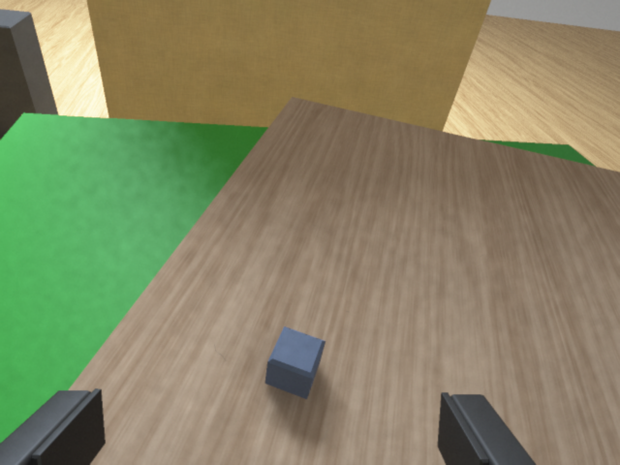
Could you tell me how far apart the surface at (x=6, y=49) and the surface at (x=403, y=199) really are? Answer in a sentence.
It's about 1442mm.
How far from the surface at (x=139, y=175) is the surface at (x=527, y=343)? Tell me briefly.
261mm
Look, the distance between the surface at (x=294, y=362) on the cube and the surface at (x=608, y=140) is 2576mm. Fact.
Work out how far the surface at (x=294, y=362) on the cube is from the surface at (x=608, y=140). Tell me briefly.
2576mm
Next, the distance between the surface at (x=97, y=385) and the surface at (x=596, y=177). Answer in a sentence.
I get 420mm.
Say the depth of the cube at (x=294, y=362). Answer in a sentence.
That's 166mm.
